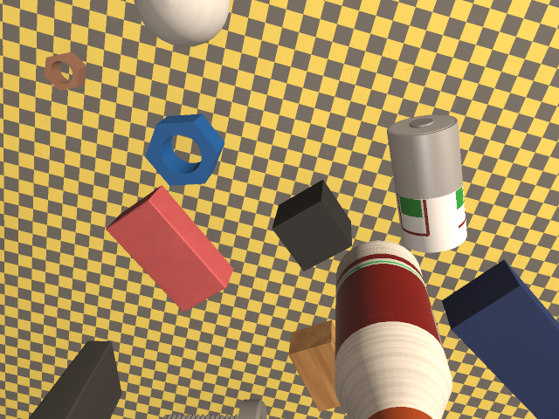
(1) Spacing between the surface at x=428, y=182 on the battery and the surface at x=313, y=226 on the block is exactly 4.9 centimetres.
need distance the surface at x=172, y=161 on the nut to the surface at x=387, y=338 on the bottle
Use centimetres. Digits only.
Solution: 11.5
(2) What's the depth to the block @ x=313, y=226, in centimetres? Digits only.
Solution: 19.6
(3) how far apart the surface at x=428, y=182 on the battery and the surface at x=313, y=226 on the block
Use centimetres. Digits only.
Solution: 4.9
